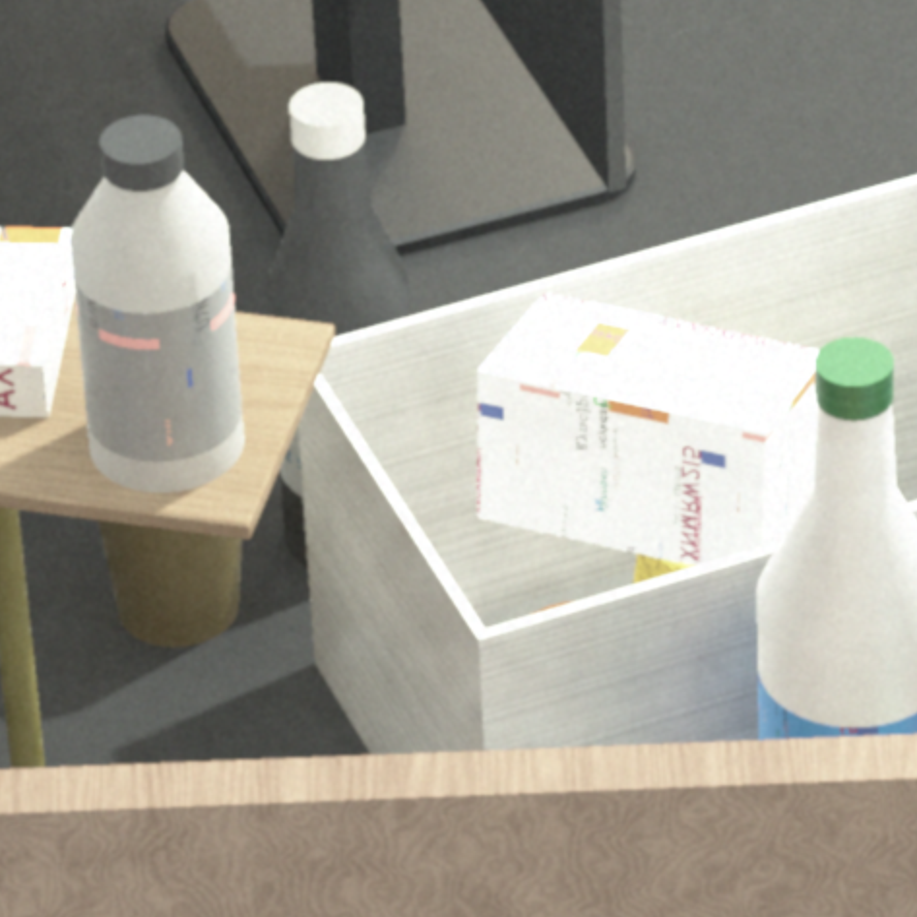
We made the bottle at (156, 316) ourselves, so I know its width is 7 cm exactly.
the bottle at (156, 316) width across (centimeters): 7
